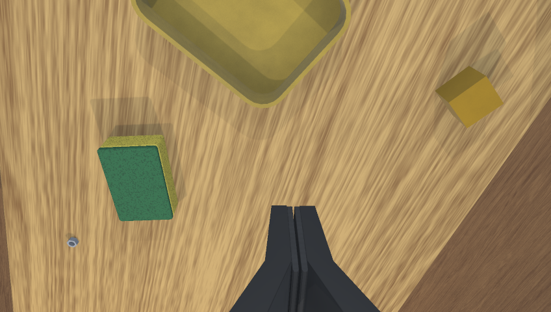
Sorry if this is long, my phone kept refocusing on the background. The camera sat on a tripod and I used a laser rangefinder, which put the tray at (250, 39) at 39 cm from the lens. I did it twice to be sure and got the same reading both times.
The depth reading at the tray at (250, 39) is 39 cm.
